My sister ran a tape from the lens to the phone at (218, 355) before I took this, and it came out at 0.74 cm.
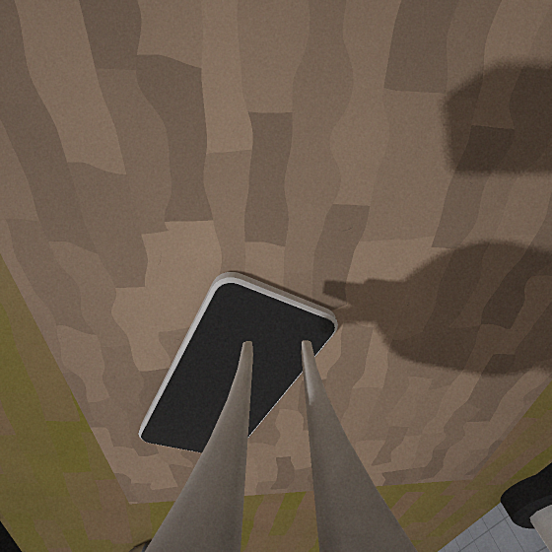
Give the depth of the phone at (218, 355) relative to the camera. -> About 16.1 cm, going by the photo. Is 0.74 cm a typo?
